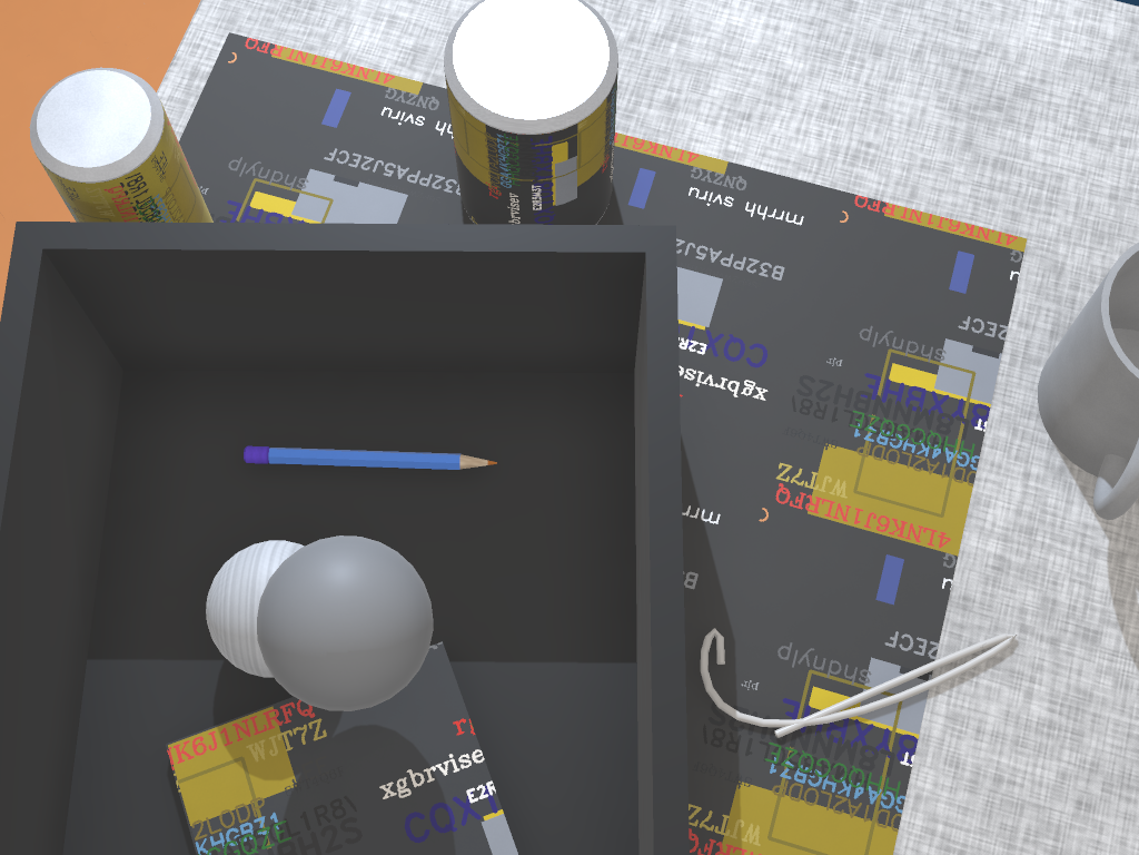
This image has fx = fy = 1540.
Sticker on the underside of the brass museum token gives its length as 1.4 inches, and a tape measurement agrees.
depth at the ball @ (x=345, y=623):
22 inches
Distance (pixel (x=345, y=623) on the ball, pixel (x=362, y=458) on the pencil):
5.6 inches
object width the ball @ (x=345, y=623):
2.6 inches
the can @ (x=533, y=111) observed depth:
25.1 inches
